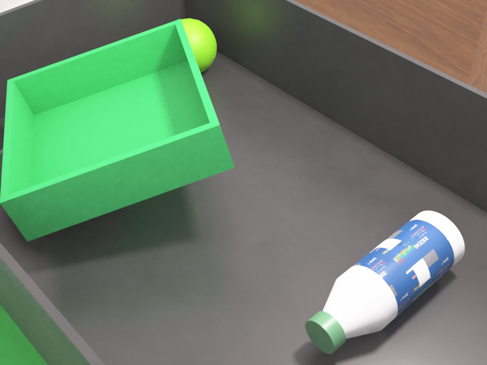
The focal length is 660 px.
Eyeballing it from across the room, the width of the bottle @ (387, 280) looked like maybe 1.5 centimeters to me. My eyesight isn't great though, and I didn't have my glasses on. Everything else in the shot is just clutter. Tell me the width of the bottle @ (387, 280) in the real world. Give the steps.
Depth ≈ 52.8 cm
Opposite edges: (362, 257), (404, 309)
Span in the image = sqrt((404 - 362)^2 + (309 - 257)^2) = 67 px
Physical span = depth * span in the image / focal length = 52.8 * 67 / 660 = 5.4 cm
